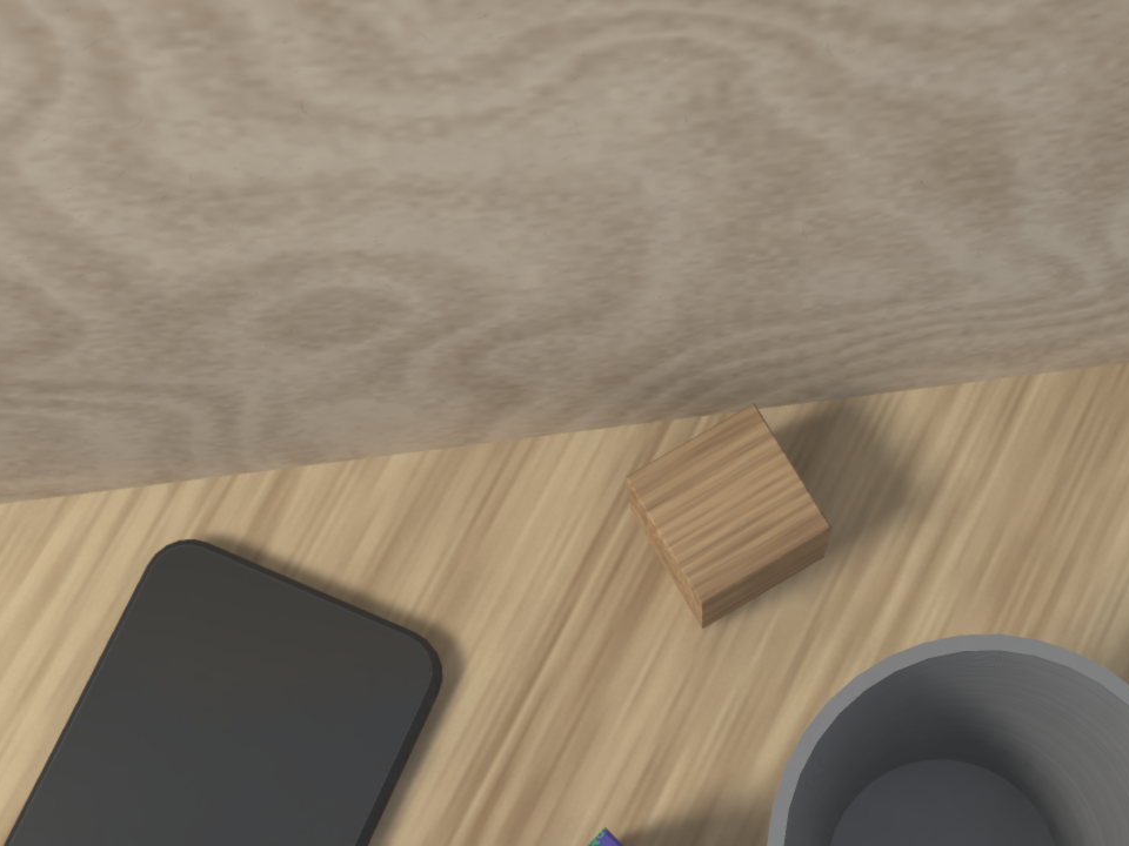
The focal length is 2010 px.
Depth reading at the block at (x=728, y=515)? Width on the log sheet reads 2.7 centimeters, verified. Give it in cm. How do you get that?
Real span ≈ 2.7 cm (as stated)
Endpoints: (659, 555), (798, 473)
Span in the image = sqrt((798 - 659)^2 + (555 - 473)^2) = 161 px
Depth = focal length * real span / span in the image = 2010 * 2.7 / 161 = 33.7 cm
